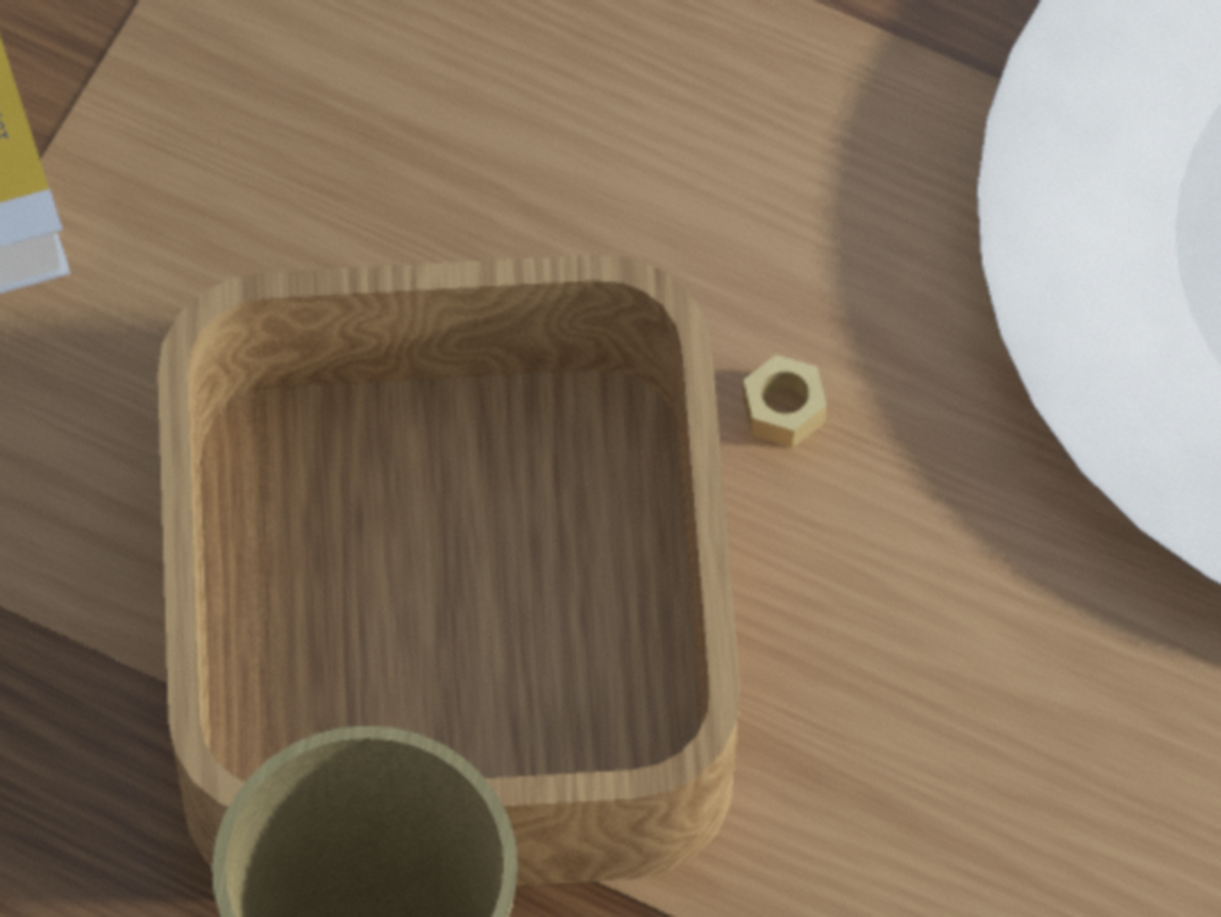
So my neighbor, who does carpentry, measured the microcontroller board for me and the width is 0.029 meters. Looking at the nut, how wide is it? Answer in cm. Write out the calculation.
Distance from the camera ≈ 131.1 cm
Edges: (748, 409), (823, 391)
Span in the image = √((823 - 748)² + (409 - 391)²) = 77 px
Focal length ≈ 5120 px
Actual span = distance from the camera · span in the image / focal length = 131.1 · 77 / 5120 = 2.0 cm
